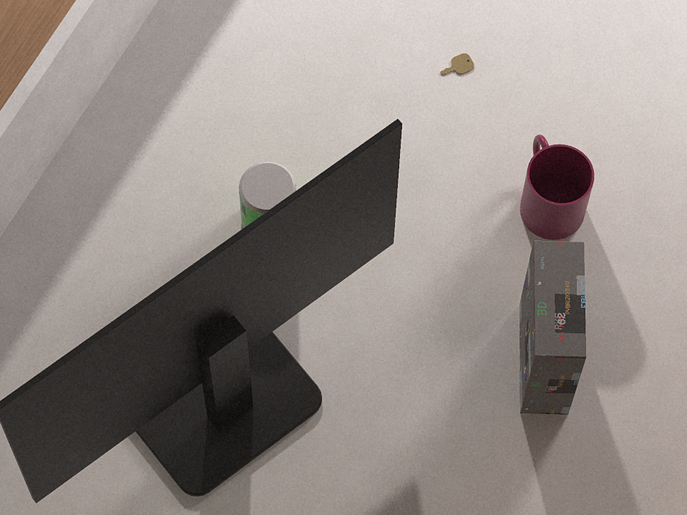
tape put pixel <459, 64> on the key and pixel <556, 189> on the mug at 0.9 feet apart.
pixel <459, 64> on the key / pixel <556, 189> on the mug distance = 0.9 feet
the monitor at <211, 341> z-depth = 10.2 feet
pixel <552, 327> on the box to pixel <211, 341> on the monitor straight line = 1.6 feet
